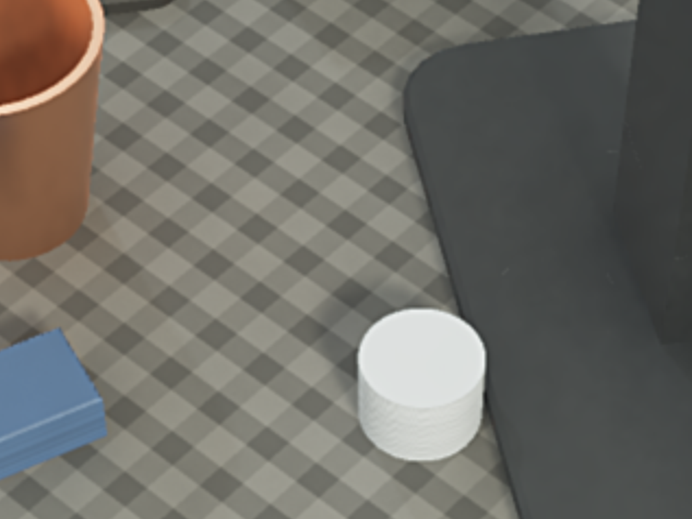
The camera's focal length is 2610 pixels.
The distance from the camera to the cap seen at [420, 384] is 0.75 m.
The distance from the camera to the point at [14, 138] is 0.76 m.
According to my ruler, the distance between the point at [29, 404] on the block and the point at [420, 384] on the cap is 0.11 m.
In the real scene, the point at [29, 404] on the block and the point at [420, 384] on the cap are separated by 0.11 m, point to point.
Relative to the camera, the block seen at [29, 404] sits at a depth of 0.73 m.
